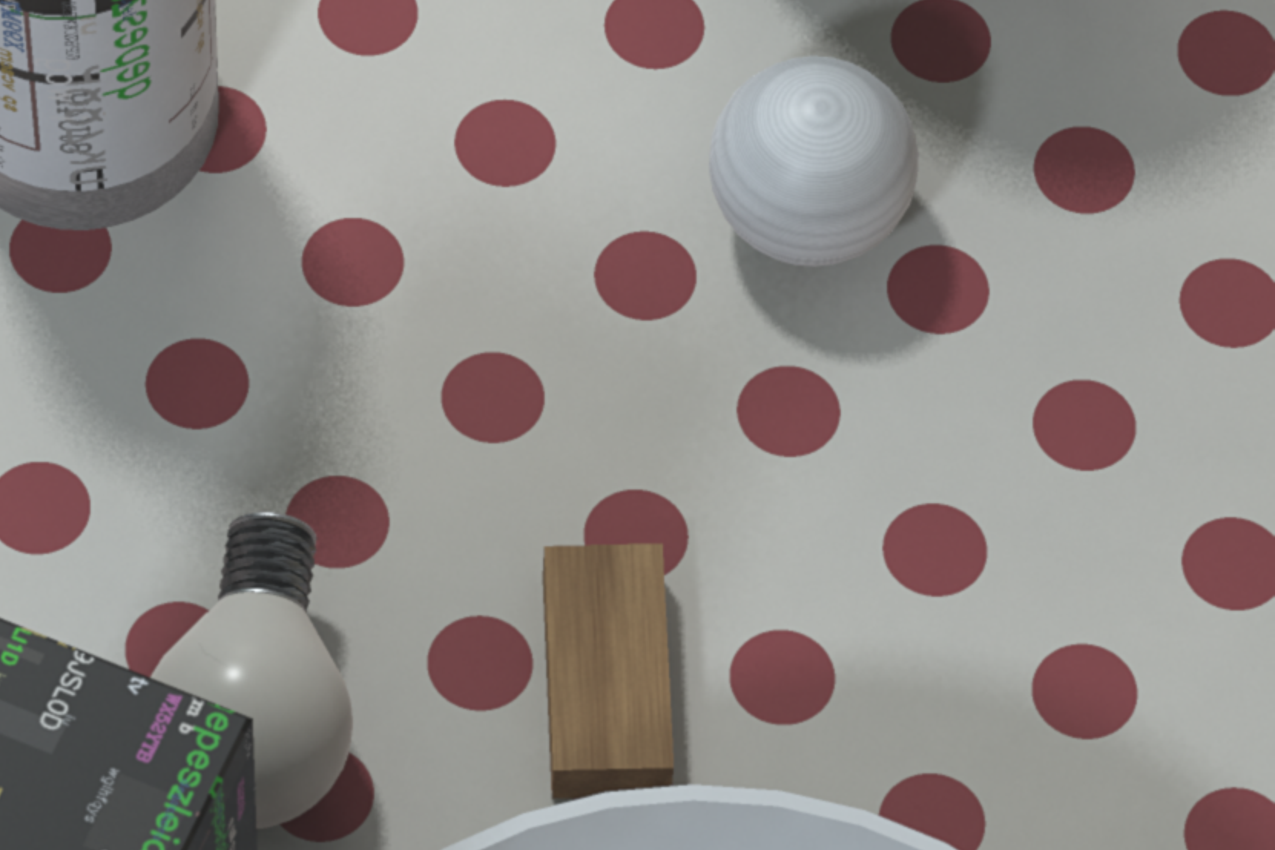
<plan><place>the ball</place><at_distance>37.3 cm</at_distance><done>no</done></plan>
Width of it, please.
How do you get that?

Distance ≈ 118.0 cm
Opposite edges: (714, 194), (912, 128)
Size in the image = √((912 - 714)² + (194 - 128)²) = 209 px
Focal length ≈ 6260 px
True size = distance · size in the image / focal length = 118.0 · 209 / 6260 = 3.9 cm
